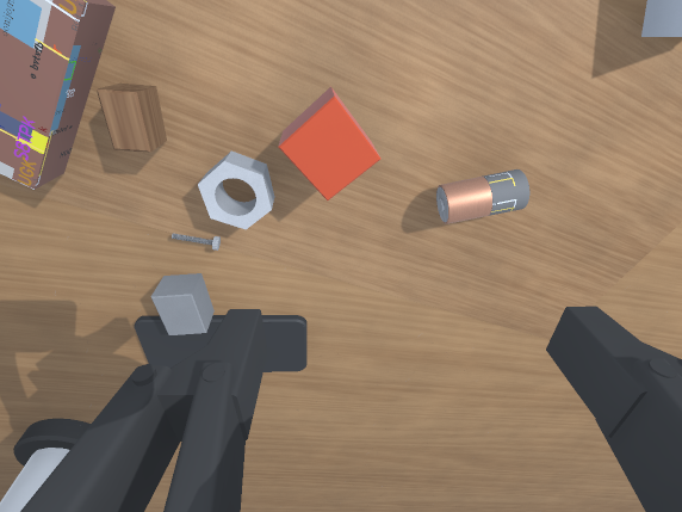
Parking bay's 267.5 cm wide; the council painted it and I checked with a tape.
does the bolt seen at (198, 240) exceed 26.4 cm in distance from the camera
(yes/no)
no
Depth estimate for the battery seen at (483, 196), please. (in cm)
I'd say 20.3 cm.
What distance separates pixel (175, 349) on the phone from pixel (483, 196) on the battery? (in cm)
Around 27 cm, point to point.
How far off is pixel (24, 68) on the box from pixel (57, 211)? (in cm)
9.8 cm or so.
